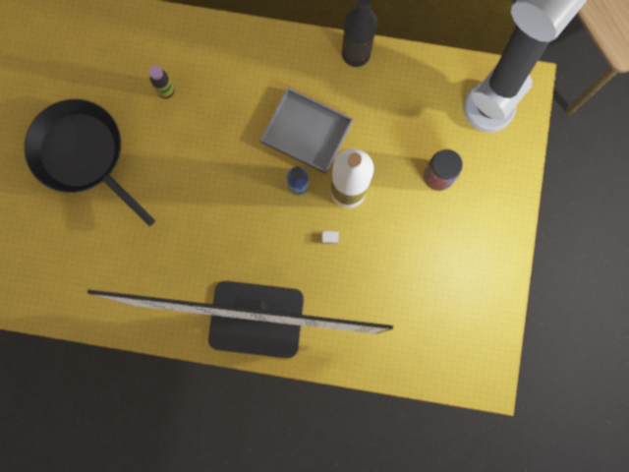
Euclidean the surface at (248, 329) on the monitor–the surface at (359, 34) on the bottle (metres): 0.75
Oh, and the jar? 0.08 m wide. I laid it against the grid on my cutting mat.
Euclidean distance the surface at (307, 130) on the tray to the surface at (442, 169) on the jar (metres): 0.4
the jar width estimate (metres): 0.08
